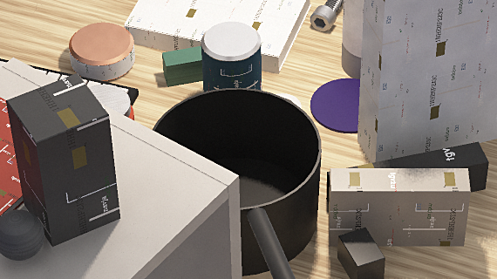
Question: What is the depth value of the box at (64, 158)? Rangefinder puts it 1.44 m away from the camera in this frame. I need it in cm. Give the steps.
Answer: Depth: about 144.0 cm, as given
There's nothing to calculate: the depth is 144.0 cm.
